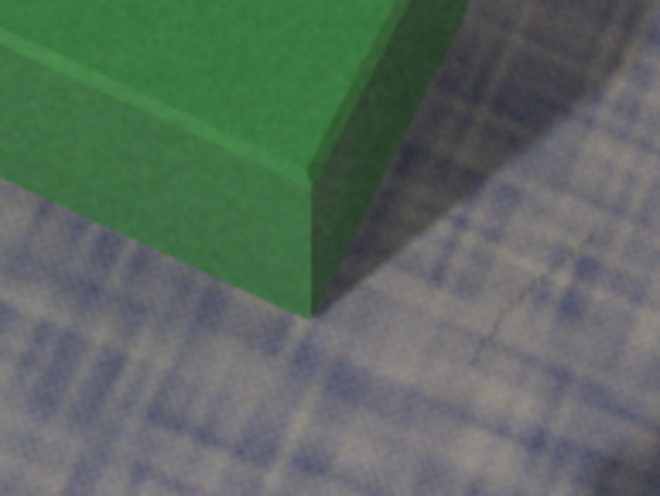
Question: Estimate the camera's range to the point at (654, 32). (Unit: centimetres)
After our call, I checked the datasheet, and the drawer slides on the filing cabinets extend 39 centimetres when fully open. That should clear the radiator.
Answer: about 23.3 cm

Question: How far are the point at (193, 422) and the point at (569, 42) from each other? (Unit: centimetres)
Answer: about 6.7 cm

